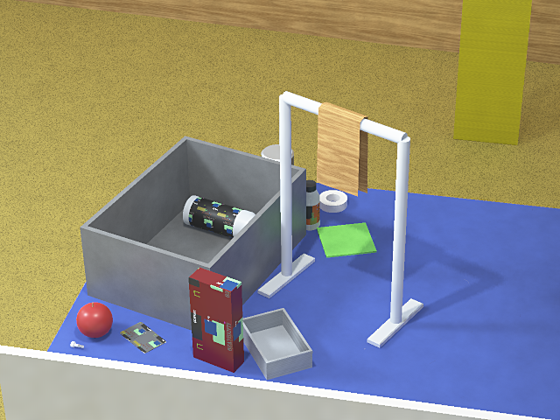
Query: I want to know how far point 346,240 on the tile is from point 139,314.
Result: about 0.49 m
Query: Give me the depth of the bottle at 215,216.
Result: about 2.93 m
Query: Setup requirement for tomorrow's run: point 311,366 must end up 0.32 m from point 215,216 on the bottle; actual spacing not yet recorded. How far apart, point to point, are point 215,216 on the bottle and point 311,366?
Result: about 0.48 m
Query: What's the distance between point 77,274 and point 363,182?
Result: about 1.71 m
